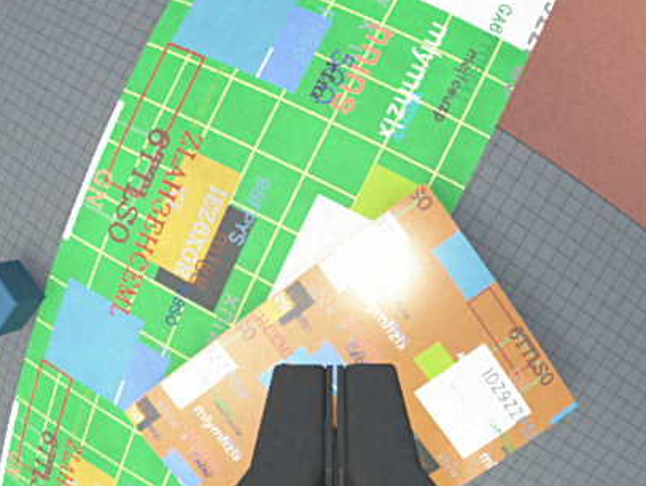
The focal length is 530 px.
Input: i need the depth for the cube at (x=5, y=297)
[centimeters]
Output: ~27.9 cm
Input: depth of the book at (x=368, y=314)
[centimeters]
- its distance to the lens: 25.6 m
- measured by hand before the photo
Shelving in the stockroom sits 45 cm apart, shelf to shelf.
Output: About 25.6 cm, going by the photo. Is 25.6 m a typo?
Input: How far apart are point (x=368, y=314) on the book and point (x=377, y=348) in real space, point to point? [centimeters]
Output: ~1.7 cm
